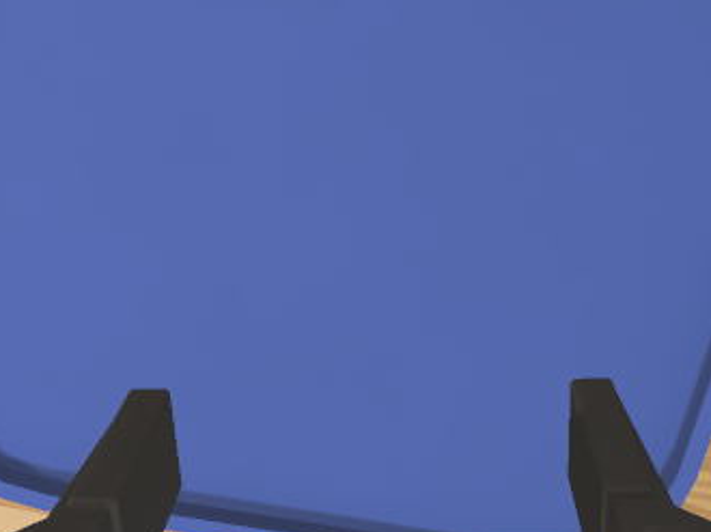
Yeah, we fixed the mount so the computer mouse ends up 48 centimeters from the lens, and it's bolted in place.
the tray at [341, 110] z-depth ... 28.1 centimeters.
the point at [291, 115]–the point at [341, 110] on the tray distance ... 1.4 centimeters.
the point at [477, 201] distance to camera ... 29 centimeters.
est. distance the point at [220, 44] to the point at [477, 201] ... 8.7 centimeters.
